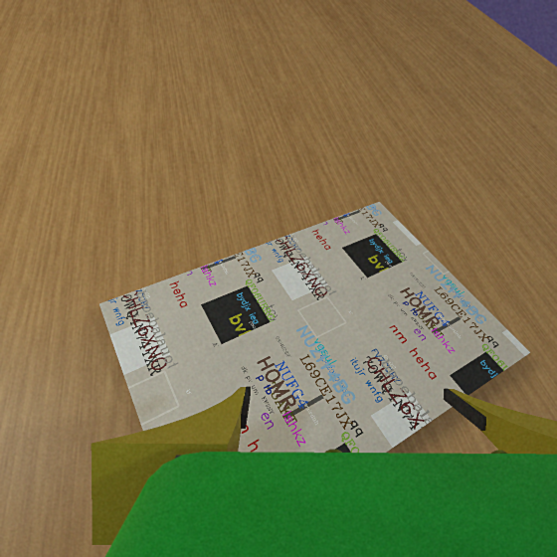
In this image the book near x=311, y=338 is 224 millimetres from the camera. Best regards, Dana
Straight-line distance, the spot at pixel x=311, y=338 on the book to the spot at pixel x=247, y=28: 506 millimetres.
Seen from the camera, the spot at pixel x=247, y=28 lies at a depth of 531 millimetres.
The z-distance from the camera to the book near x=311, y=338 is 224 millimetres.
